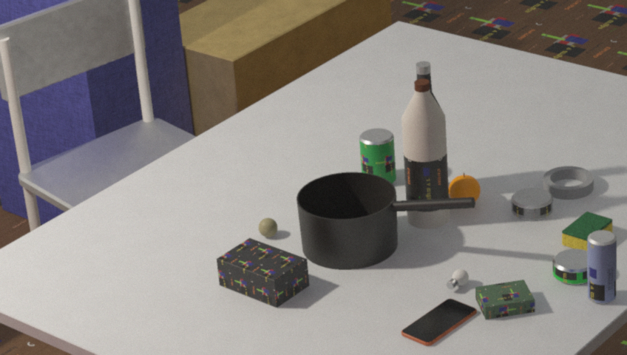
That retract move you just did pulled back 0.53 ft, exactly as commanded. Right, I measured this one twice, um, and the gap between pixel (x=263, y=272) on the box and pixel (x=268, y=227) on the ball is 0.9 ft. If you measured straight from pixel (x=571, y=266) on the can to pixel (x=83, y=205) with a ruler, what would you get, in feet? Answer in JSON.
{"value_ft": 4.2}
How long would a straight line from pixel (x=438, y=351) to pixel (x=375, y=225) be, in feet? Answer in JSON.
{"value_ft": 1.3}
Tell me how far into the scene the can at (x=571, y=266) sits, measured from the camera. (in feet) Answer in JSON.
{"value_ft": 12.8}
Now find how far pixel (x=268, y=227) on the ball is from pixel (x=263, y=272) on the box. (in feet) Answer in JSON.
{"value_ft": 0.9}
